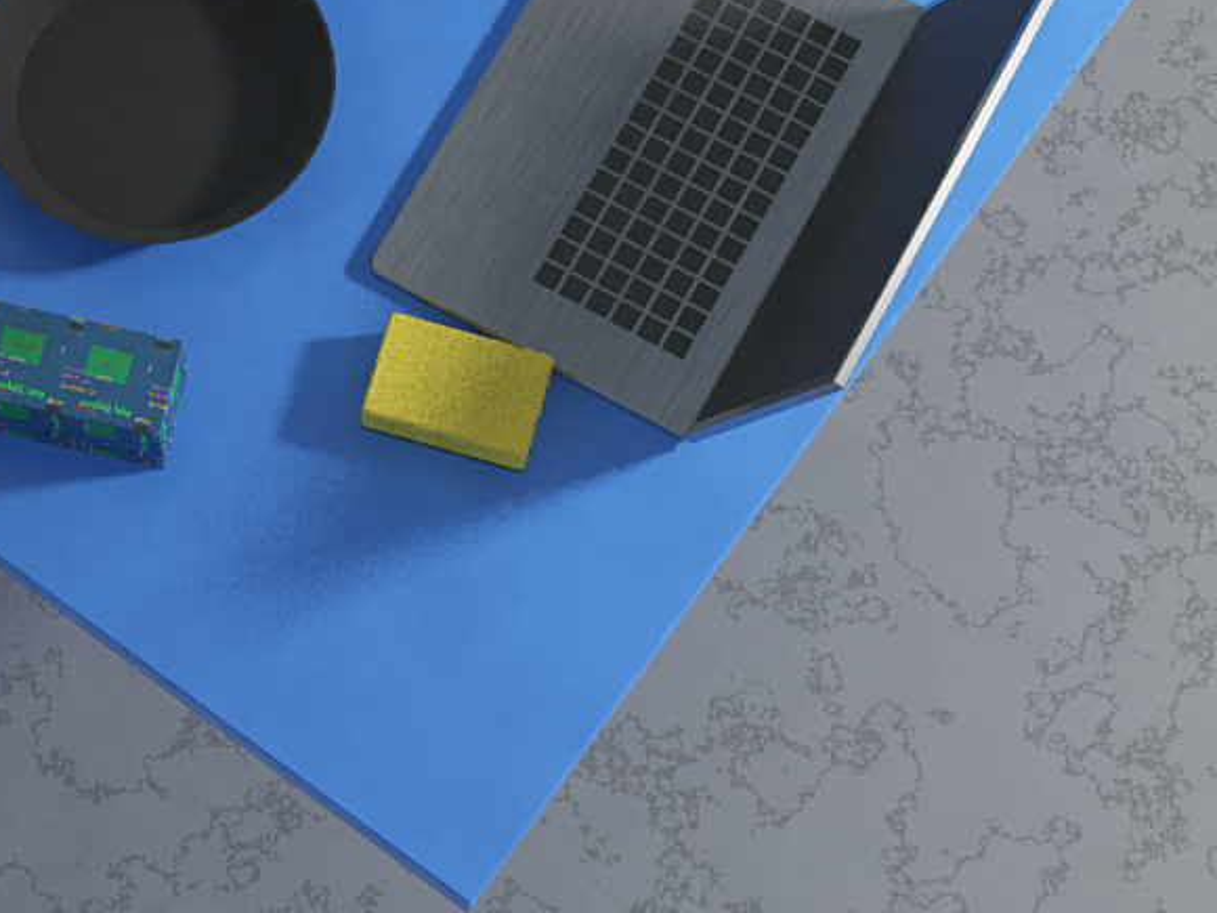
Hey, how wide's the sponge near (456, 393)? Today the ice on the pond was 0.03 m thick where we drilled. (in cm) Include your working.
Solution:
Depth: about 203.7 cm
Opposite edges: (439, 450), (472, 335)
Size in pixels = sqrt((472 - 439)^2 + (450 - 335)^2) = 120 px
Focal length: about 3190 px
Real size = depth * size in pixels / focal length = 203.7 * 120 / 3190 = 7.7 cm
